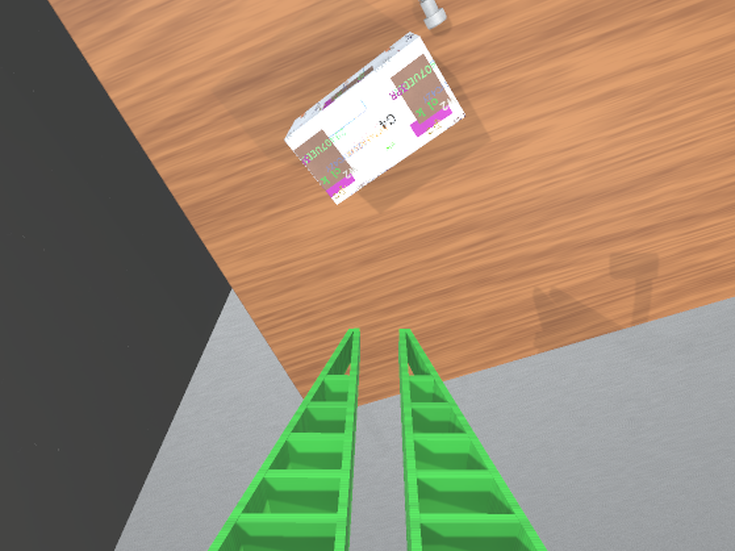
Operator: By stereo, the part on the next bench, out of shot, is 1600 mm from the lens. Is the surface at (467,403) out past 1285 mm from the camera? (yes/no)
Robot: Yes.
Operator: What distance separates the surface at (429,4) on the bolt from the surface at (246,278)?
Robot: 340 mm.
